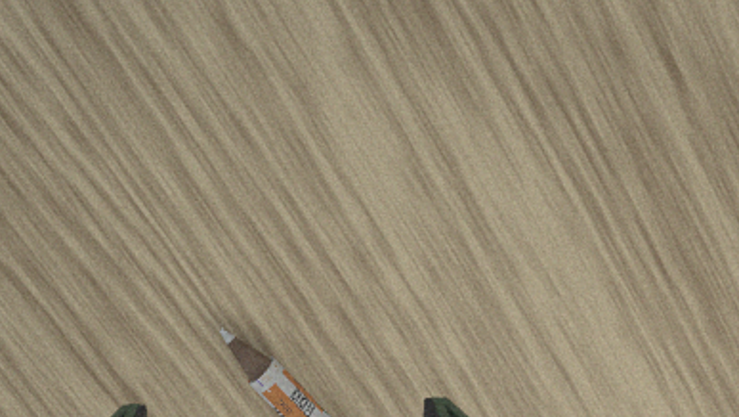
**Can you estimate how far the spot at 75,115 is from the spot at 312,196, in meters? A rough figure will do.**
0.09

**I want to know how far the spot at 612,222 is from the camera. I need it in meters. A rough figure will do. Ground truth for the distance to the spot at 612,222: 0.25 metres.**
0.25

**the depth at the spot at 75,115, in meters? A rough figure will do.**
0.22

